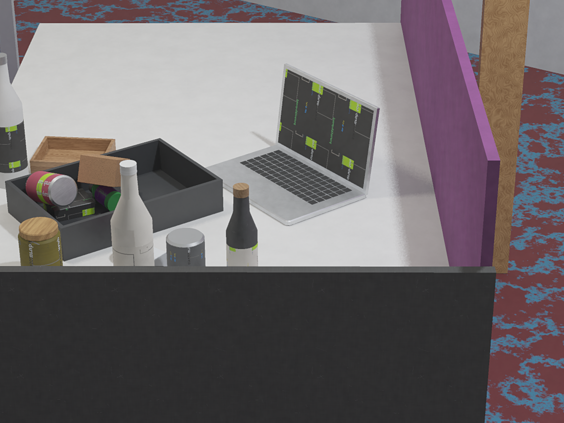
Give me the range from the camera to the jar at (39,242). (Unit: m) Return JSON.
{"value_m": 2.72}

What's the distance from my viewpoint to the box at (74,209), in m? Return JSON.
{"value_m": 2.97}

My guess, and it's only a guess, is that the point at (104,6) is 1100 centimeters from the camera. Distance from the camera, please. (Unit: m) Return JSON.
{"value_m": 6.45}

